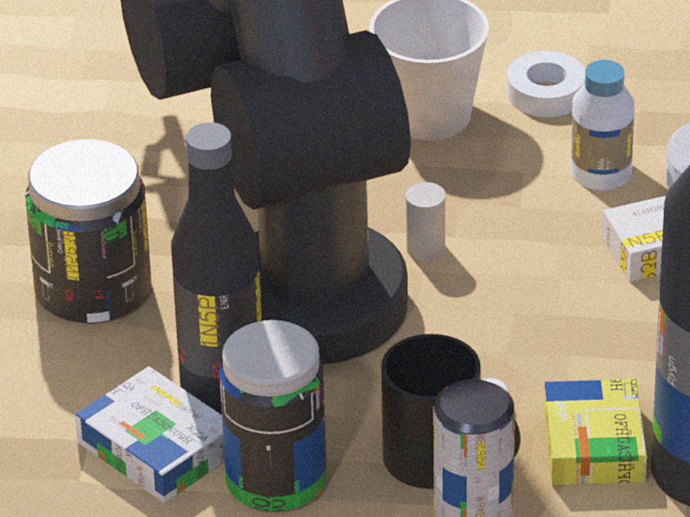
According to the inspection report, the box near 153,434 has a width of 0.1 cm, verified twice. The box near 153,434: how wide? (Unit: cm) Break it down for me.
0.1 cm can't be right, so I'll go by the picture.
Distance ≈ 247.5 cm
Edges: (103, 396), (210, 471)
Size in the image = √((210 − 103)² + (471 − 396)²) = 131 px
Focal length ≈ 3550 px
Real size = distance × size in the image / focal length = 247.5 × 131 / 3550 = 9.1 cm
